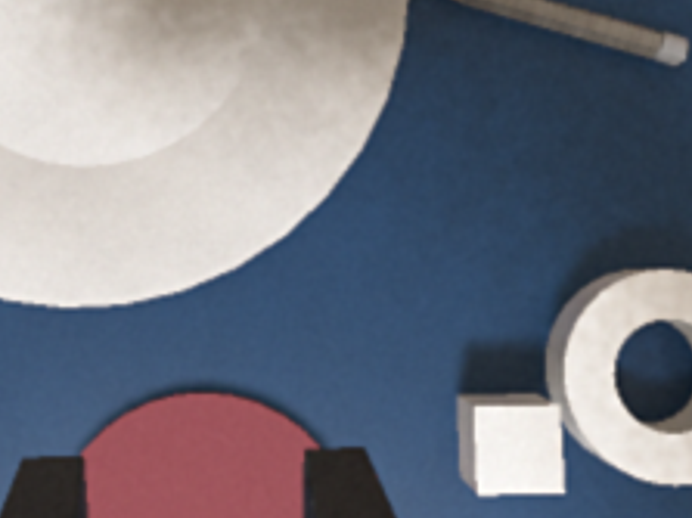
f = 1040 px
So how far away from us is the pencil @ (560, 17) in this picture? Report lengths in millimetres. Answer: 320
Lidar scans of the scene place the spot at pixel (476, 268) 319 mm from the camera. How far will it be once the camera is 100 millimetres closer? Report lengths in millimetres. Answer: 219
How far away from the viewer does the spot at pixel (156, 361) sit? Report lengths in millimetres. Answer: 310
